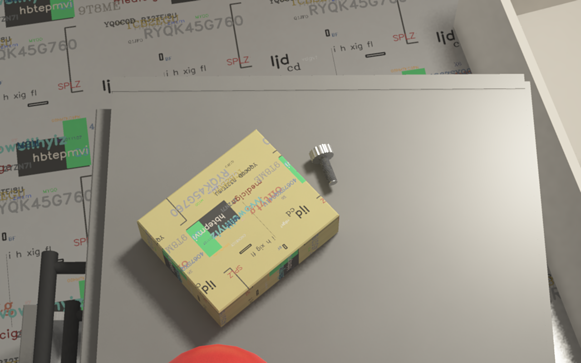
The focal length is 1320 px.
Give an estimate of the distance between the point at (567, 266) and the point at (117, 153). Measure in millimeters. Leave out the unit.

560

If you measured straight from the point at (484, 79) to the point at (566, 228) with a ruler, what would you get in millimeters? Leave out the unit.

404

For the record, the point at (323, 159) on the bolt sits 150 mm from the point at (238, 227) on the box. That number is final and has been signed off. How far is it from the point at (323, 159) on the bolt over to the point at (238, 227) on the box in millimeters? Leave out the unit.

150

